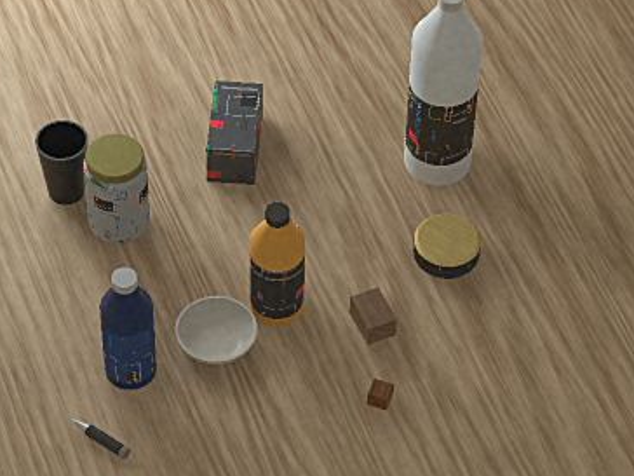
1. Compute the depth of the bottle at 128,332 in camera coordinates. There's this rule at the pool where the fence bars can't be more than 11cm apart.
297cm
